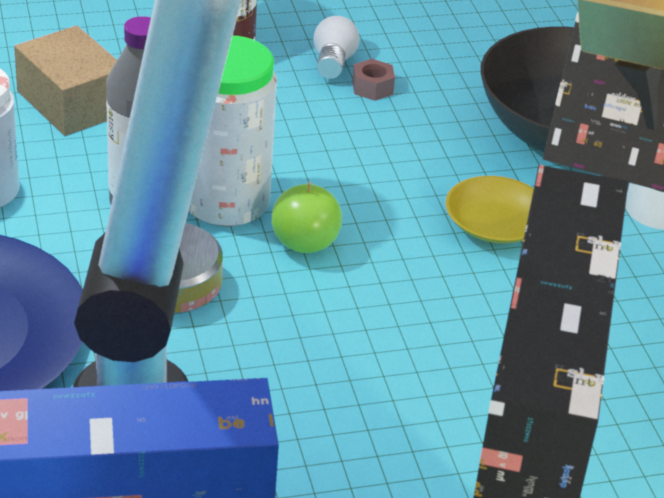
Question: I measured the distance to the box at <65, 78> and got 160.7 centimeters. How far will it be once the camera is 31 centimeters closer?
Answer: 129.7 centimeters

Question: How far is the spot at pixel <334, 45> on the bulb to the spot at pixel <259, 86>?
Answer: 30 centimeters

